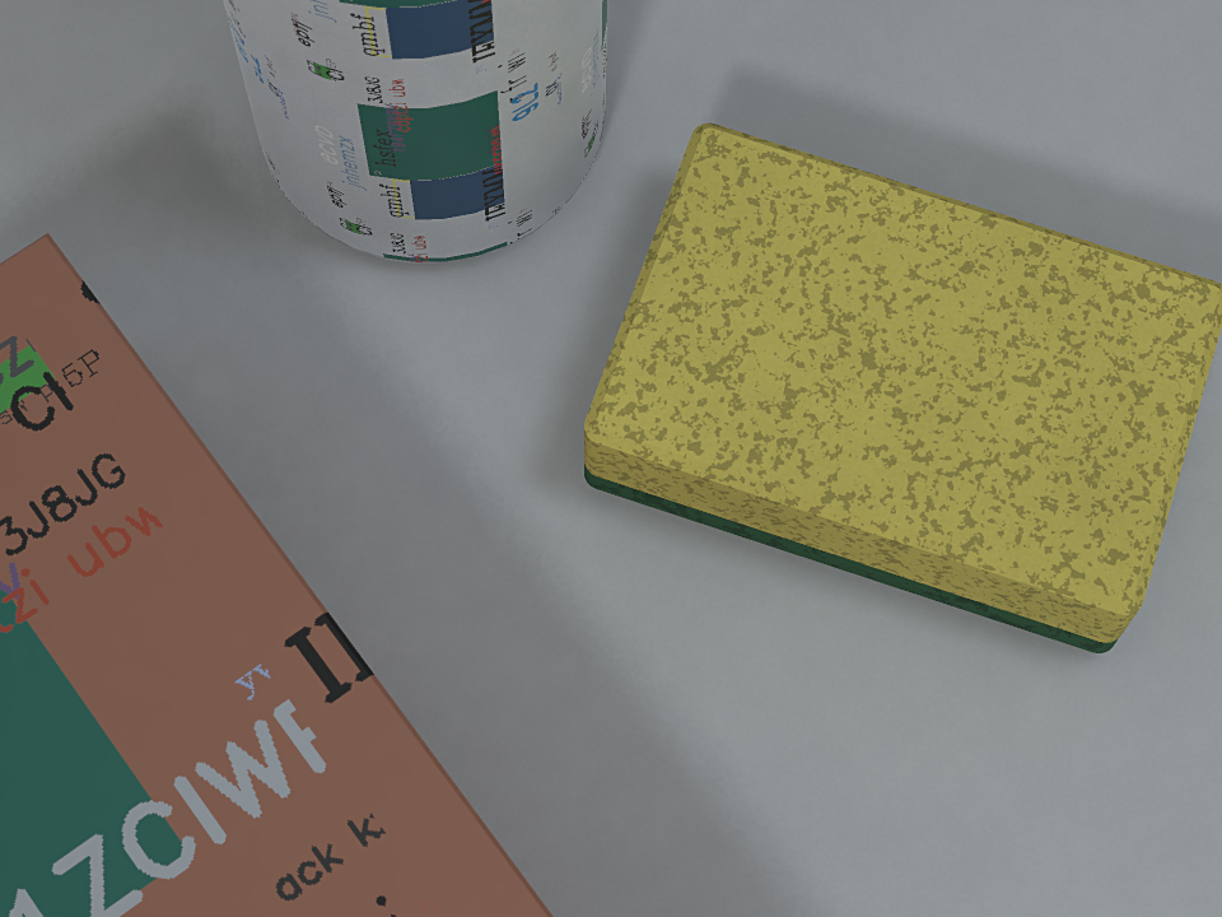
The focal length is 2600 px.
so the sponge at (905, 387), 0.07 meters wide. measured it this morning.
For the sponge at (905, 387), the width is 0.07 meters.
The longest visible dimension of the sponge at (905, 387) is 0.1 meters.
